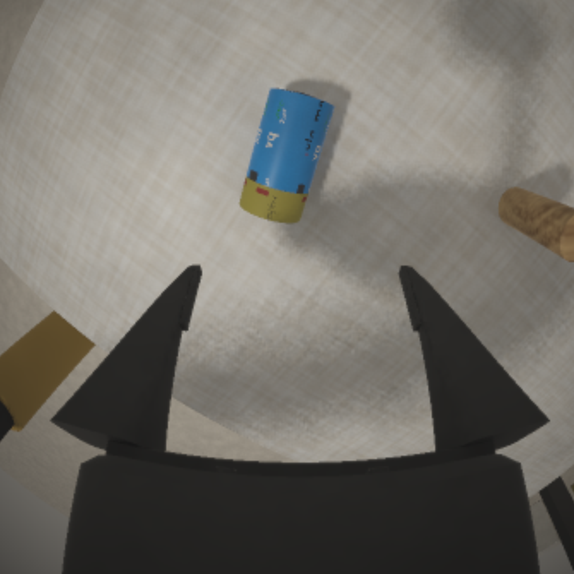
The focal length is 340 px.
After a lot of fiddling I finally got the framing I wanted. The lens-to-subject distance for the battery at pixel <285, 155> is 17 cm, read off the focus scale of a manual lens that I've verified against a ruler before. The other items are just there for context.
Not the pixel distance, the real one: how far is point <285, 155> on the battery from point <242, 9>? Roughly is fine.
11 cm.
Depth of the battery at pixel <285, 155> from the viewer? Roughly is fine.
17 cm.
